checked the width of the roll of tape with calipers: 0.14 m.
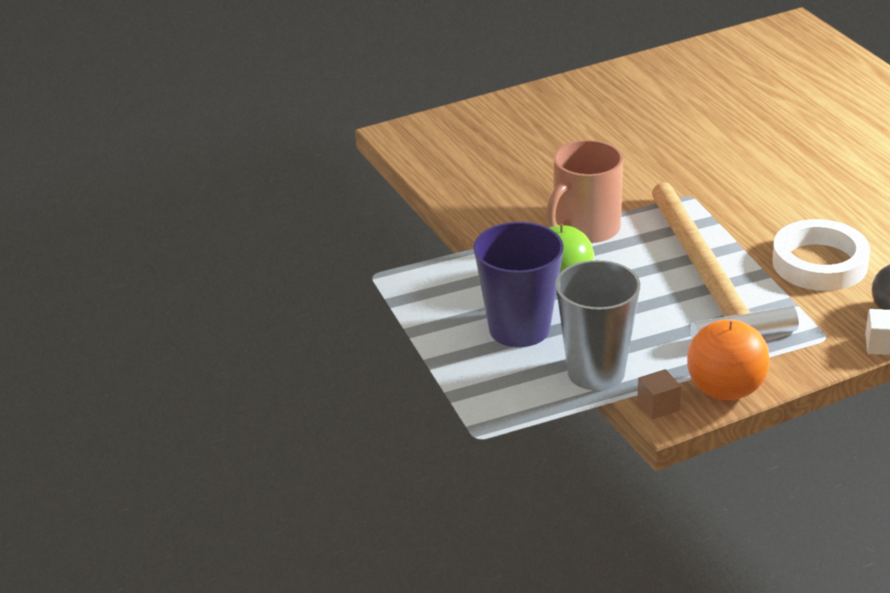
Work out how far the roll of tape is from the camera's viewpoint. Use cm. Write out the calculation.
Actual span = 14.0 cm (as stated)
Opposite edges: (774, 251), (867, 259)
Span in pixels = sqrt((867 - 774)^2 + (259 - 251)^2) = 93 px
Focal length ≈ 1750 px
Distance = focal length * actual span / span in pixels = 1750 * 14.0 / 93 = 263.4 cm
